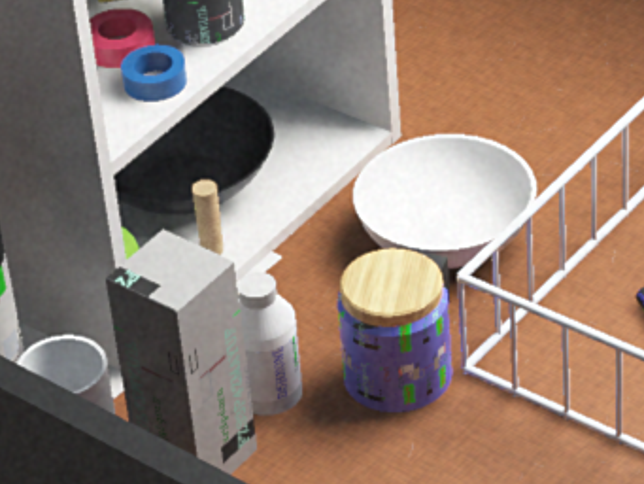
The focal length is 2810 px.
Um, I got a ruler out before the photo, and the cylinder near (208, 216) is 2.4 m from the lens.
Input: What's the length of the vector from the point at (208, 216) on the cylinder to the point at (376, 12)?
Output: 0.24 m
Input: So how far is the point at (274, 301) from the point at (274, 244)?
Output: 0.22 m
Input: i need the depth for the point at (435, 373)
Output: 2.26 m
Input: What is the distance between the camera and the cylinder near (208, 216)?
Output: 2.4 m
